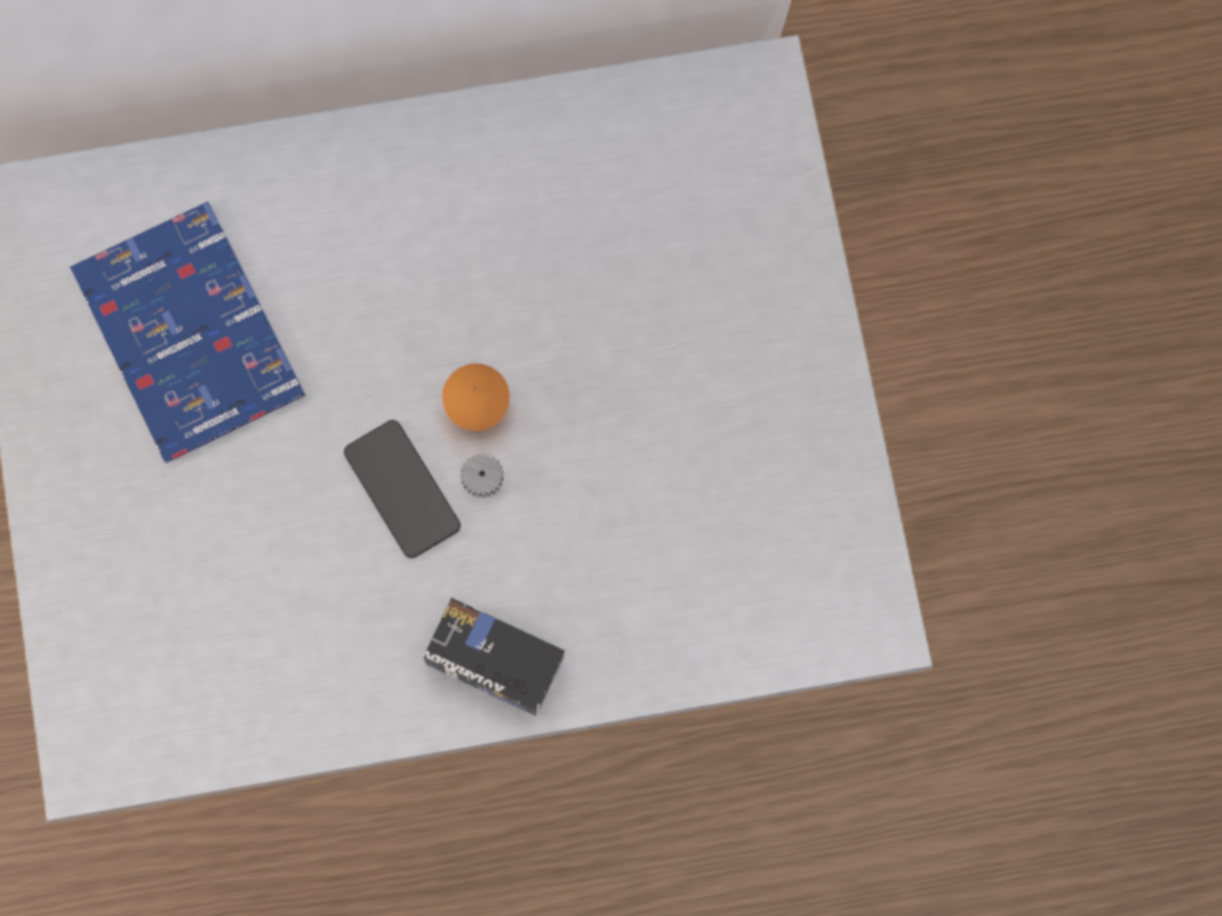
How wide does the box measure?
0.07 m

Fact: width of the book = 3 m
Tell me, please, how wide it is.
That 3 m doesn't fit this picture. I'd estimate 0.17 m.

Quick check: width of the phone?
0.07 m

